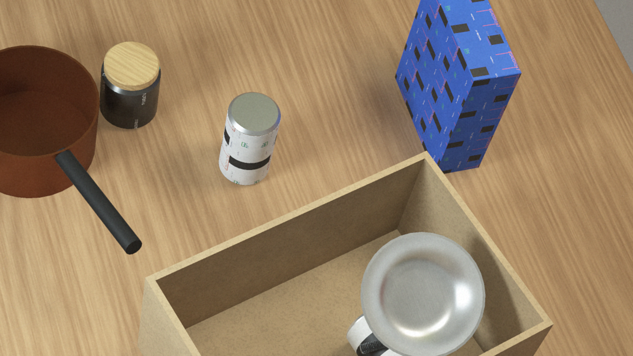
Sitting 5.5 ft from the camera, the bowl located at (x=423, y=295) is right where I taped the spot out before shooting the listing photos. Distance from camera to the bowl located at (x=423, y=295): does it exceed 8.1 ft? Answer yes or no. No
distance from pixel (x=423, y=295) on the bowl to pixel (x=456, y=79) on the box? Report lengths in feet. Roughly 0.9 ft
